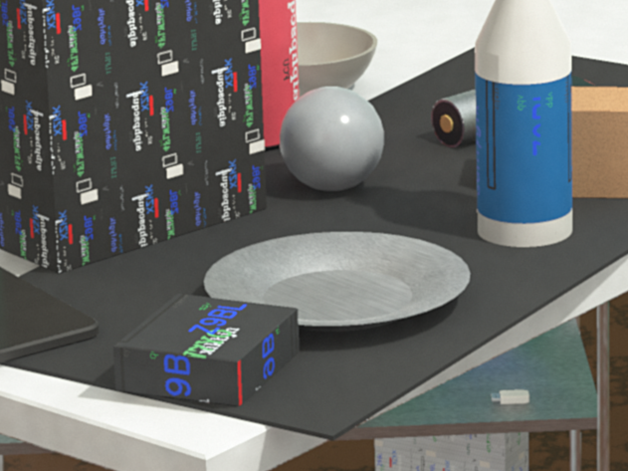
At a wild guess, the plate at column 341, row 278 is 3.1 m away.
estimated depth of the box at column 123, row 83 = 2.2 m.
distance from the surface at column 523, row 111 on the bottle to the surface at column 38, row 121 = 0.3 m.
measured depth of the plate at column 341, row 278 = 2.2 m.
